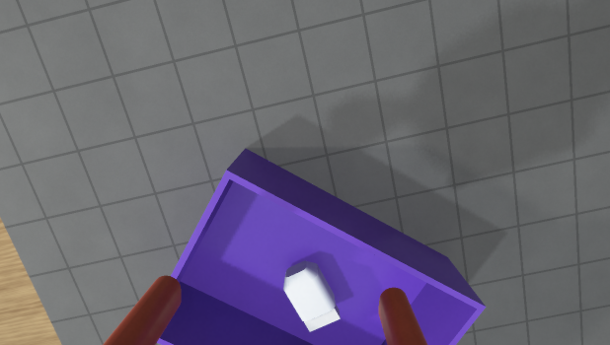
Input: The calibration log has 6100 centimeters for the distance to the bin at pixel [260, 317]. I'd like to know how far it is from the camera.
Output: I think there's been a mix-up: it looks like 24 centimeters, not 6100 centimeters.
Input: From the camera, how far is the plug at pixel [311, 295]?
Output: 21.4 centimeters
